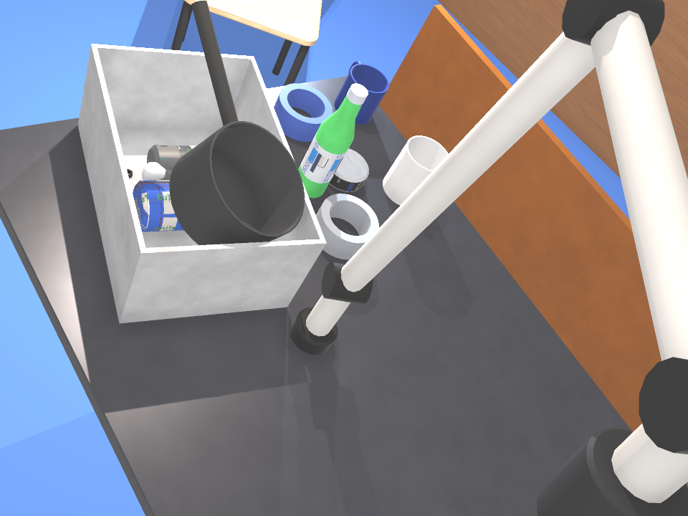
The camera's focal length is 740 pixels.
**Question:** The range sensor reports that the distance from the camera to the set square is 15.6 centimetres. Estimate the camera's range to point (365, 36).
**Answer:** ~328.3 centimetres

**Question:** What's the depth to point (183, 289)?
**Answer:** ~101.2 centimetres

